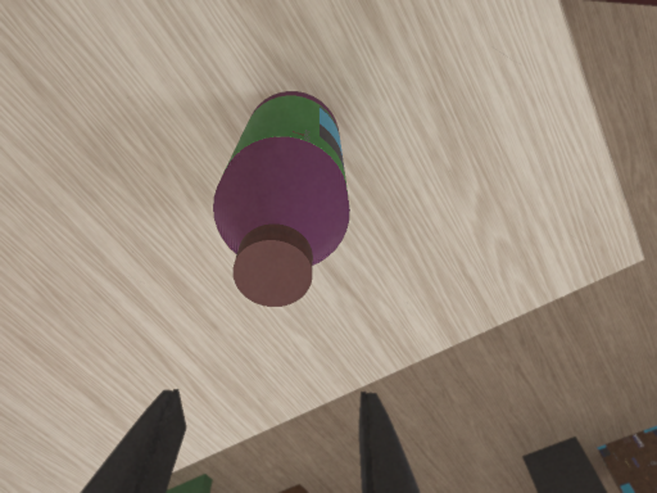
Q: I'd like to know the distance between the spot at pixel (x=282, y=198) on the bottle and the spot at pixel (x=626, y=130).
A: About 129.8 centimetres.
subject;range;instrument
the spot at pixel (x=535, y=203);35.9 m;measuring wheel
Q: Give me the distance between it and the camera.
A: It looks closer to 35.9 centimetres, so I'd double-check that 35.9 m.
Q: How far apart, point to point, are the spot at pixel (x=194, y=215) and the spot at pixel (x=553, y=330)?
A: About 145 centimetres.
